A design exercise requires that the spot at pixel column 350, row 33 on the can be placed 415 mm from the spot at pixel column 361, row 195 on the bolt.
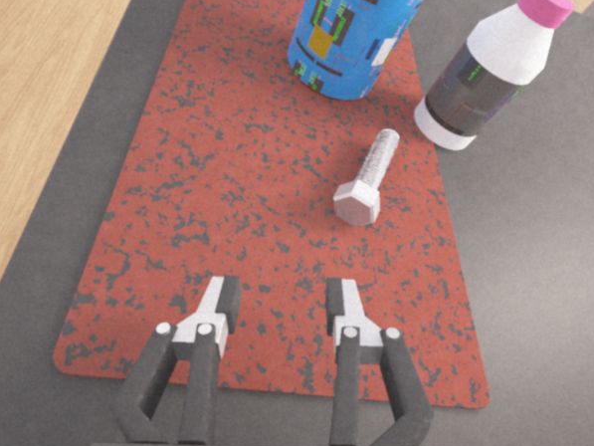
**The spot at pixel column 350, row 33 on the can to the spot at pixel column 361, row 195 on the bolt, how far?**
roughly 112 mm

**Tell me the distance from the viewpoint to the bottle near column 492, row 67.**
roughly 252 mm

